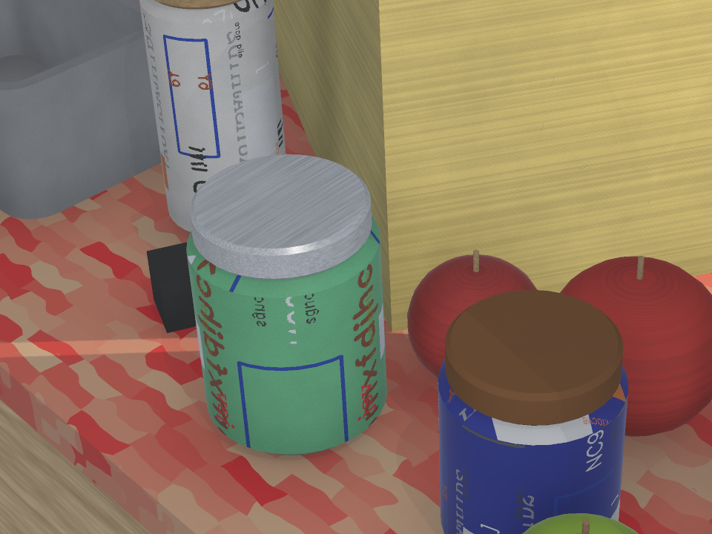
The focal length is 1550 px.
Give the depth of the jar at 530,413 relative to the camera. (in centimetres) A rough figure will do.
55
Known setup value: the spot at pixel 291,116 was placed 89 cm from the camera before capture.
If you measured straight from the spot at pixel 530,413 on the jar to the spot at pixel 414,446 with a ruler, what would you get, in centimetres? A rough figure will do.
12
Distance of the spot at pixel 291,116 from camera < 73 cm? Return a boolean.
False
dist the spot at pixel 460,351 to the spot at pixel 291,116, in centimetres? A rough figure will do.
36
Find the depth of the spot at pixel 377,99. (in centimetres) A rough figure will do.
66
